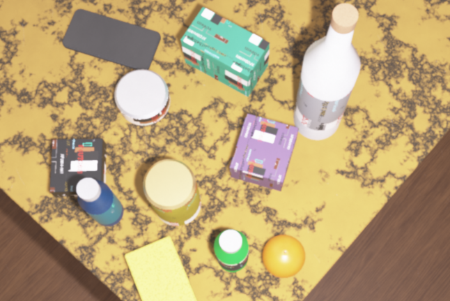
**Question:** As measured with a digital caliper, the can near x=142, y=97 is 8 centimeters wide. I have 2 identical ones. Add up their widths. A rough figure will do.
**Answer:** 16 centimeters

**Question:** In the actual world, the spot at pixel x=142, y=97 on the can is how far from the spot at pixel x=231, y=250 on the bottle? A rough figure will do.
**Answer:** approximately 29 centimeters

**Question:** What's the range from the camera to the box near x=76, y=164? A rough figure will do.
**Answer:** approximately 90 centimeters

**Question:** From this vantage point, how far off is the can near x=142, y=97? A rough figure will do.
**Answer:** approximately 91 centimeters

